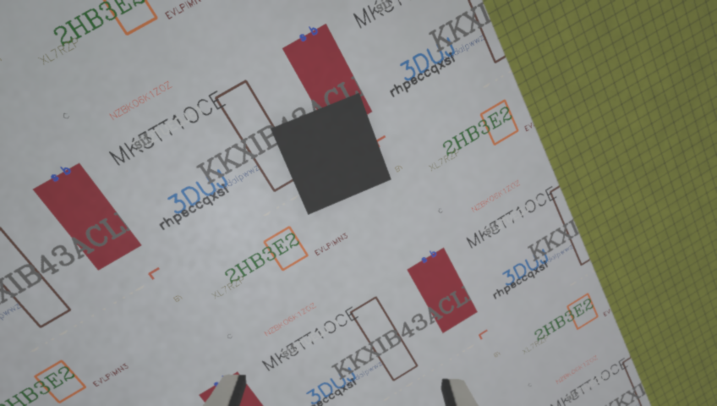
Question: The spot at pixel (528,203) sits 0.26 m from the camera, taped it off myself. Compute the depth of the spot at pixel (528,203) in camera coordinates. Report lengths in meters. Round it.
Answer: 0.26 m.

